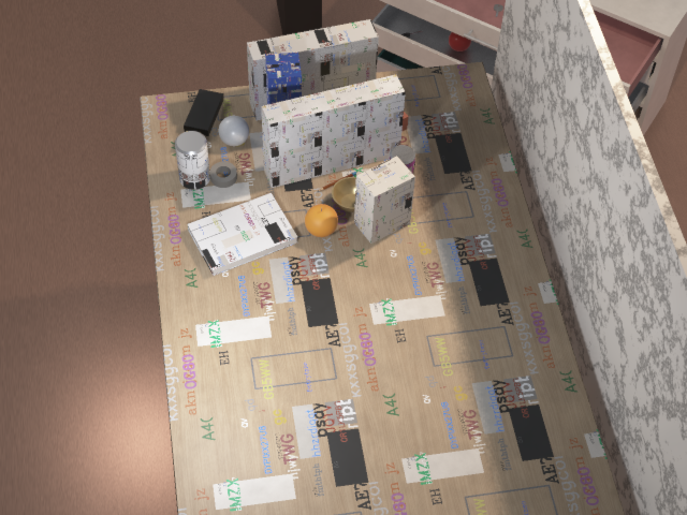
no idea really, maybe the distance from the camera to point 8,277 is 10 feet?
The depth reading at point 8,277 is 12 feet.
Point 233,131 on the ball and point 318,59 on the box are 0.8 feet apart.
